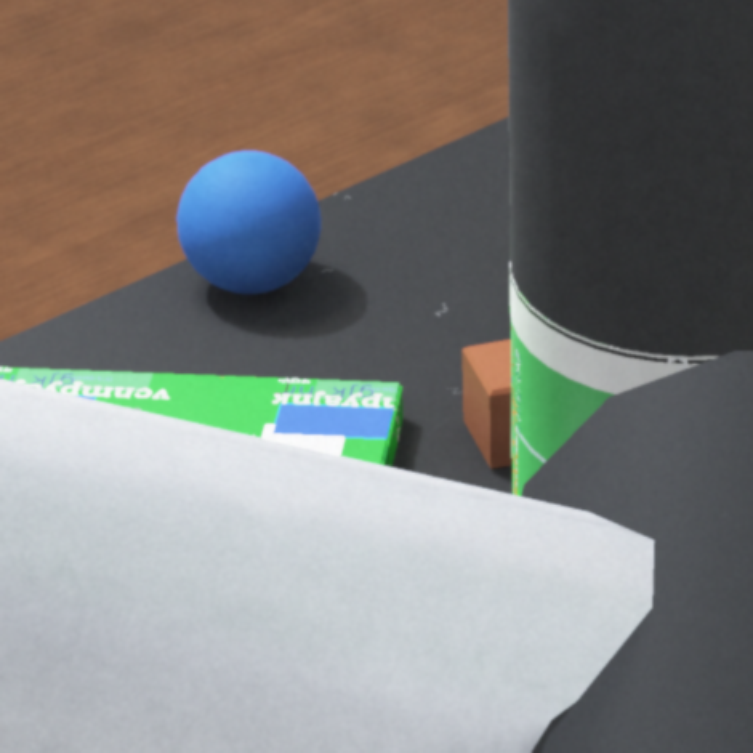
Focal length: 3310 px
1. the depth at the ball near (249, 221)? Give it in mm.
Roughly 1062 mm.
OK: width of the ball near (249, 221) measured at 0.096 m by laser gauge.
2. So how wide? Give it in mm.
96 mm.
